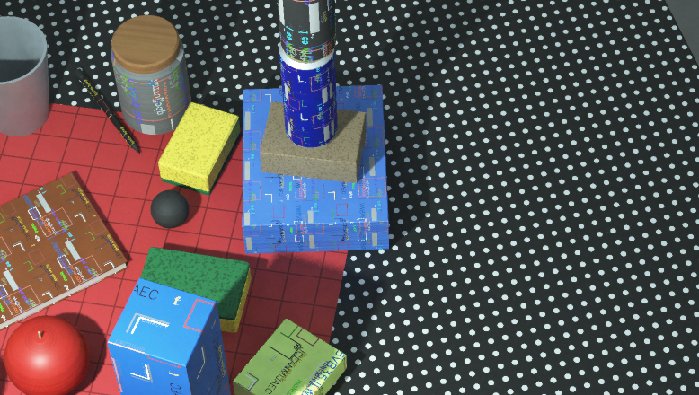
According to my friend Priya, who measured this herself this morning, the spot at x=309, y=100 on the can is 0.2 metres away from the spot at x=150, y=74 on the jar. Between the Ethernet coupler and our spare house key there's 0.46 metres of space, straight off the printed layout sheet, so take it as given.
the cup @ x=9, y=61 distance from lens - 1.94 metres.
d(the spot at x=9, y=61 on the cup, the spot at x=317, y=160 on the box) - 0.37 metres.
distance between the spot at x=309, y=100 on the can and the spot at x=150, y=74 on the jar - 0.2 metres.
